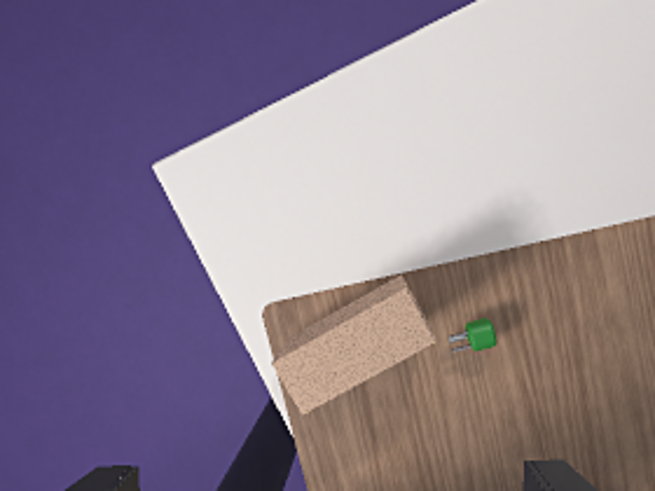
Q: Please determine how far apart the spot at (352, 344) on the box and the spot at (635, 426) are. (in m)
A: 0.3 m
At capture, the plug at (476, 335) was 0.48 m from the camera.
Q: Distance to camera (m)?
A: 0.48 m
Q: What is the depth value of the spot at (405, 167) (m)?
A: 0.509 m
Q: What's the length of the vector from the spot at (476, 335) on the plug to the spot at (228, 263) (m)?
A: 0.236 m
